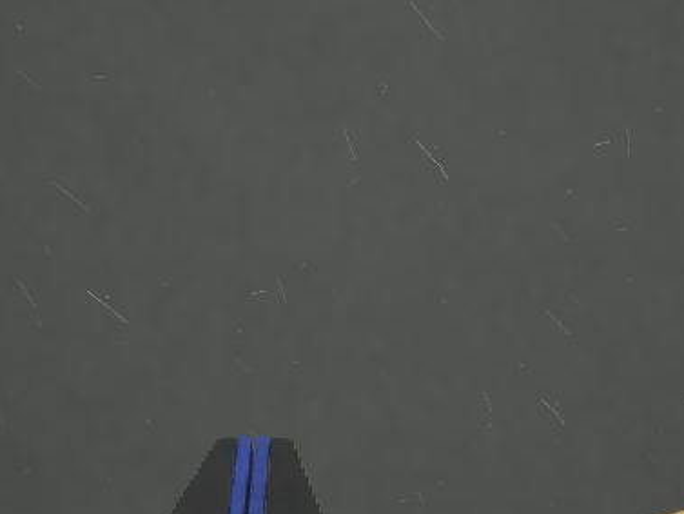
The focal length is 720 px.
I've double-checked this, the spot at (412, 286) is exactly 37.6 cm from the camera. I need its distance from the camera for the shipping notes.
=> Depth: 37.6 cm.
